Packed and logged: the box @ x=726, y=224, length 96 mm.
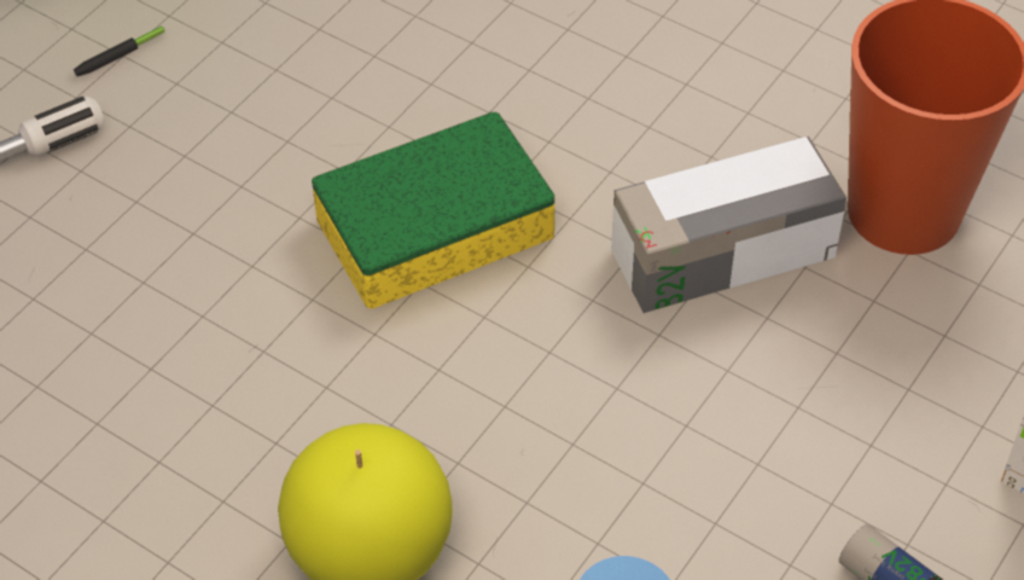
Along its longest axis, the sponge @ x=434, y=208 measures 90 mm.
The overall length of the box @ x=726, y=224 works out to 96 mm.
